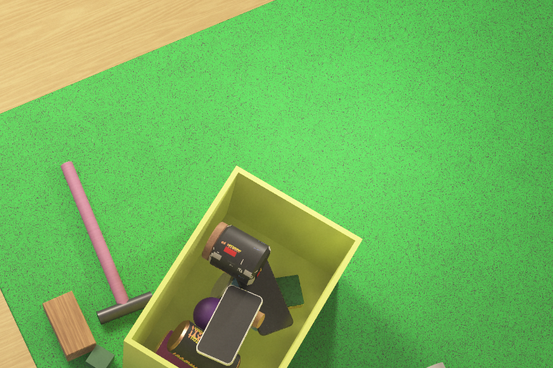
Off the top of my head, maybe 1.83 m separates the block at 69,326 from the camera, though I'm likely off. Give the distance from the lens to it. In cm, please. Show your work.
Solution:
Real span ≈ 6.1 cm
Opposite edges: (55, 332), (85, 319)
Span in the image = sqrt((85 - 55)^2 + (332 - 319)^2) = 33 px
Focal length ≈ 1130 px
Depth = focal length * real span / span in the image = 1130 * 6.1 / 33 = 208.9 cm
